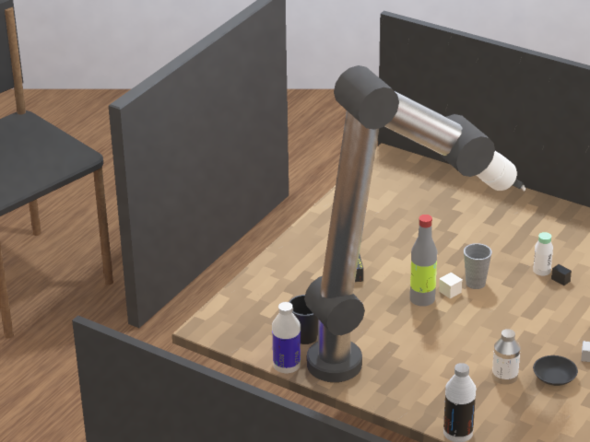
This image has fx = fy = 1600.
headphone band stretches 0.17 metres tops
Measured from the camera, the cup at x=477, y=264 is 3.8 metres away.
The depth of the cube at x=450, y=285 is 3.8 metres.
